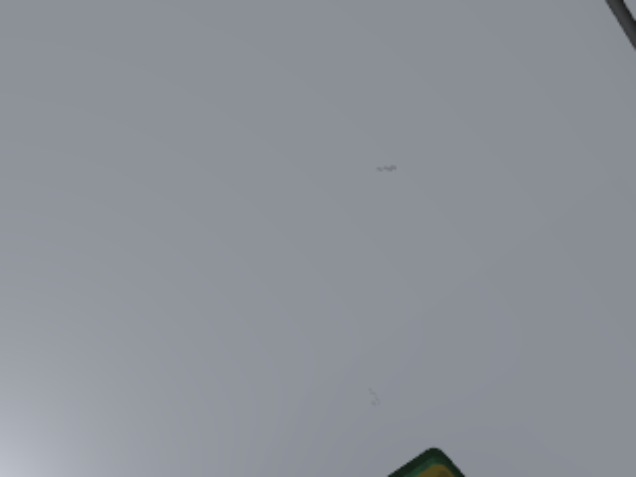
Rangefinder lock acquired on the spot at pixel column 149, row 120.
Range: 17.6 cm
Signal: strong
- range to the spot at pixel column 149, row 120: 17.6 cm
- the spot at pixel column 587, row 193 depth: 18.5 cm
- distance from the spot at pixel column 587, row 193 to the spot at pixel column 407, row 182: 3.2 cm
